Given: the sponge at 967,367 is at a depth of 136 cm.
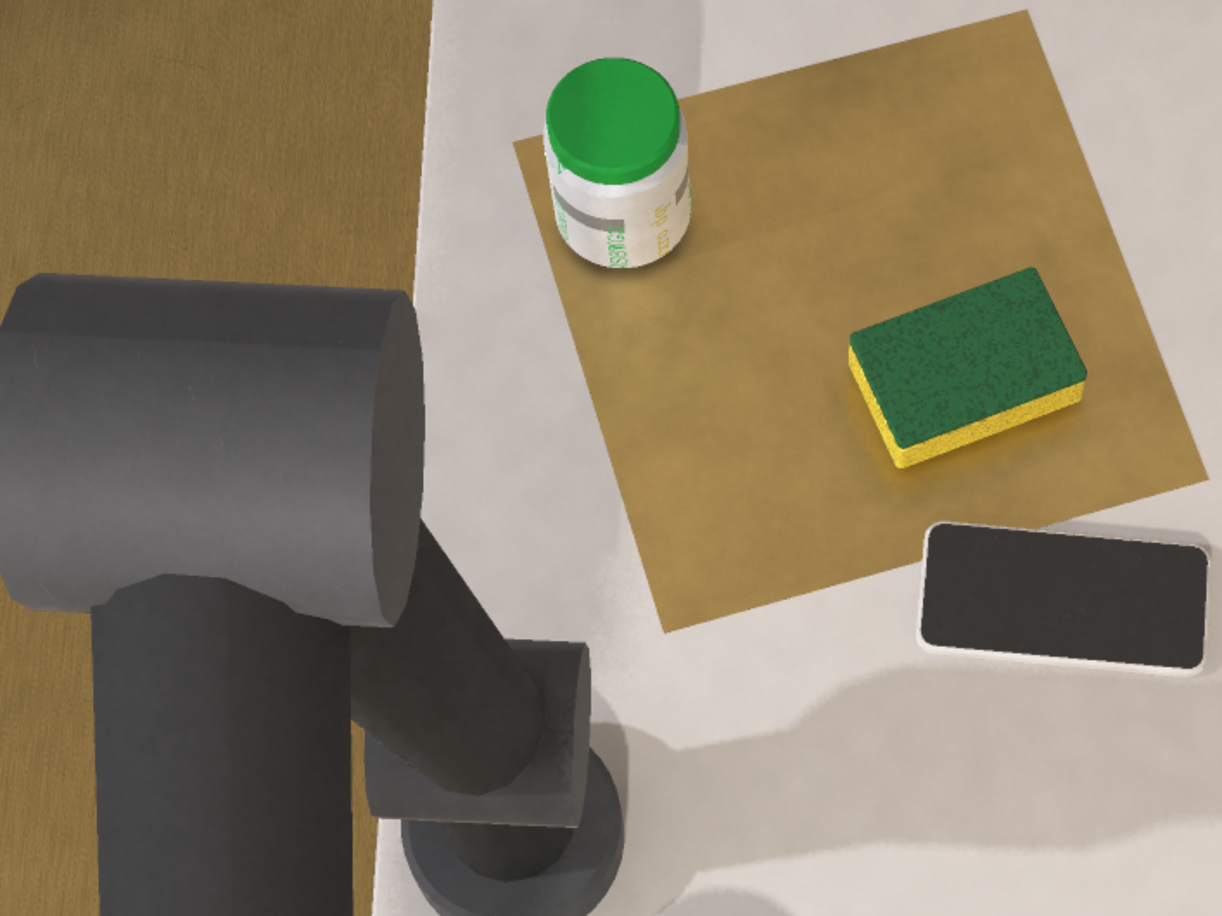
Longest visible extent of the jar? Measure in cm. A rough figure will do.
11
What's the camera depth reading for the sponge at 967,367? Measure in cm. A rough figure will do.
136
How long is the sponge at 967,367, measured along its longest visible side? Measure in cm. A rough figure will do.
11
